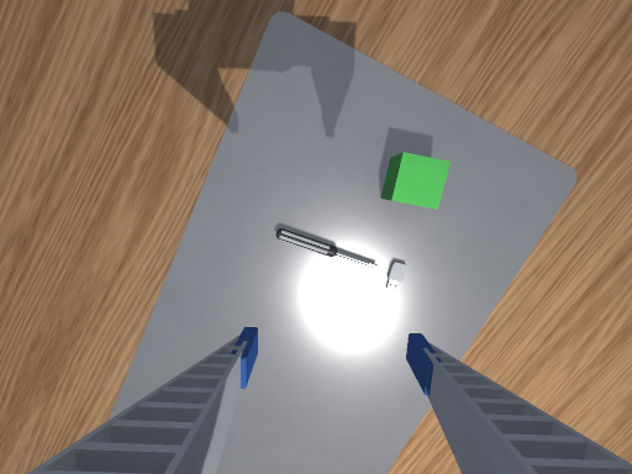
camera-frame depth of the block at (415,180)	0.246 metres
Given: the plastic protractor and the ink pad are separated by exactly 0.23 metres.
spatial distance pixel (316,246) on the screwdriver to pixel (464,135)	0.193 metres
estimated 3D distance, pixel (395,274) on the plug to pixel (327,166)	0.141 metres
